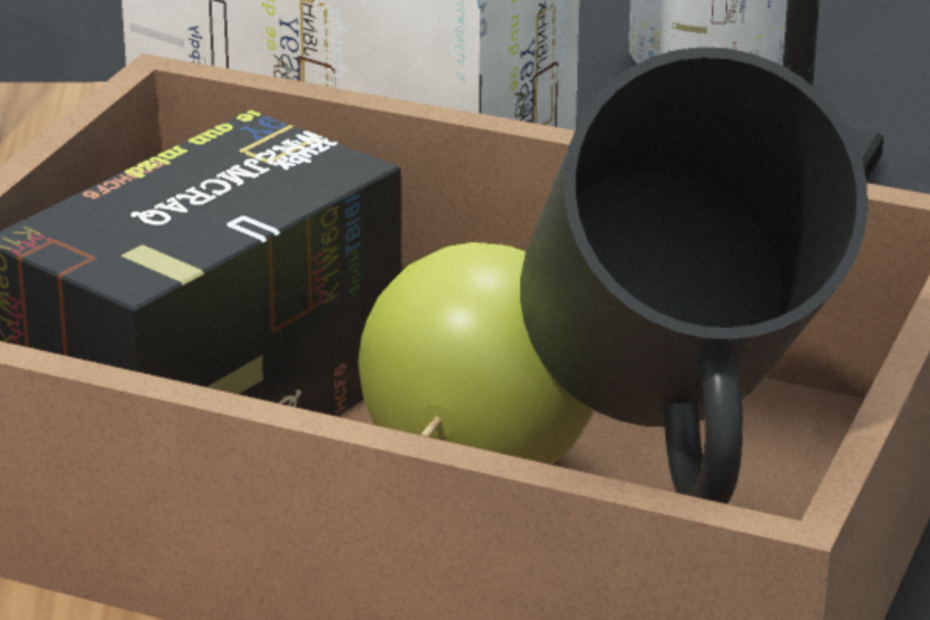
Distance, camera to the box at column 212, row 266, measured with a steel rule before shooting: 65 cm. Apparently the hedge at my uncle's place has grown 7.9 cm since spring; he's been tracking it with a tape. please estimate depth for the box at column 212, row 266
65 cm.

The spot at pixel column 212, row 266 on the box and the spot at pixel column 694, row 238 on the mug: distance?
11.9 cm.

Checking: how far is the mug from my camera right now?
65.5 cm.

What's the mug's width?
6.3 cm.

